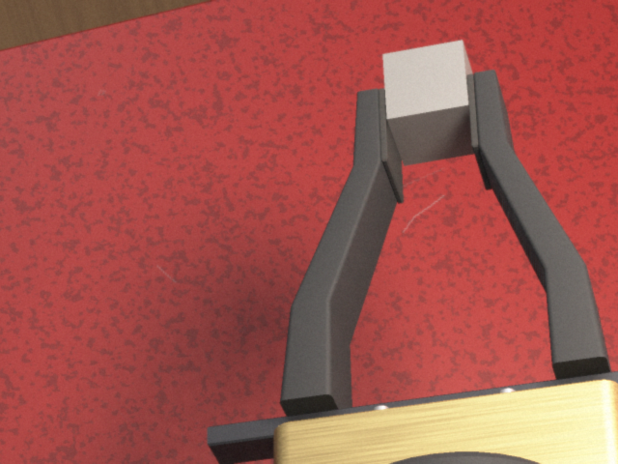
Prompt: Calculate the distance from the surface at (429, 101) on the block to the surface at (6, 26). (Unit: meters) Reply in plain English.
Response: My estimate is 1.236 m.

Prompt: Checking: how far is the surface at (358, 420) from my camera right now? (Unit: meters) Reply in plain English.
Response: Roughly 0.591 m.

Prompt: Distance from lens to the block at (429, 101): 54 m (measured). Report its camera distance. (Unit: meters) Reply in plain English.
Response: About 0.645 m, going by the photo. Is 54 m a typo?

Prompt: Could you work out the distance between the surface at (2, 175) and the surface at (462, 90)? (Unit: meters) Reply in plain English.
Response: About 0.234 m.

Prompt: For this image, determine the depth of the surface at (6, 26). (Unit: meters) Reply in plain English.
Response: It's roughly 1.841 m from the lens.

